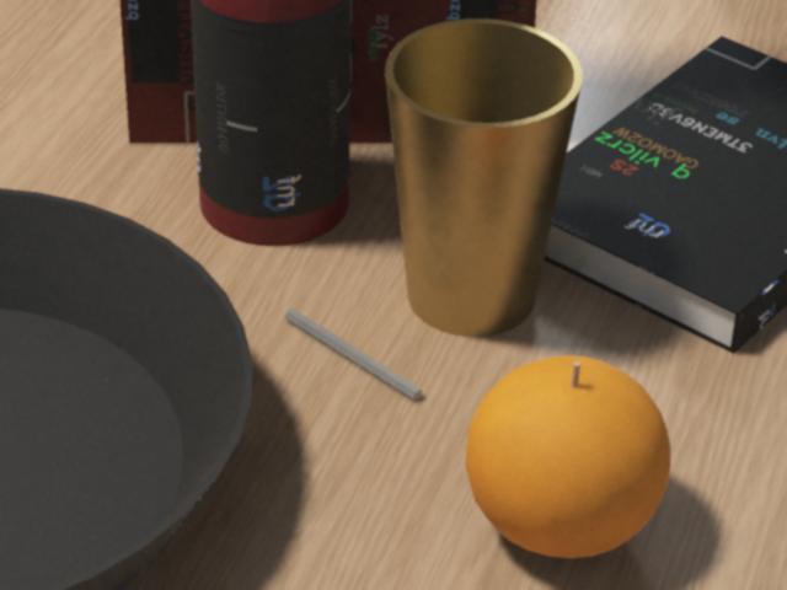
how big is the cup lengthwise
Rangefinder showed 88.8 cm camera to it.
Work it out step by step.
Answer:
Depth = 88.8 cm (as stated)
Endpoints: (478, 19), (509, 330)
Size in pixels = √((509 - 478)² + (330 - 19)²) = 313 px
Focal length ≈ 2210 px
True size = depth · size in pixels / focal length = 88.8 · 313 / 2210 = 12.6 cm
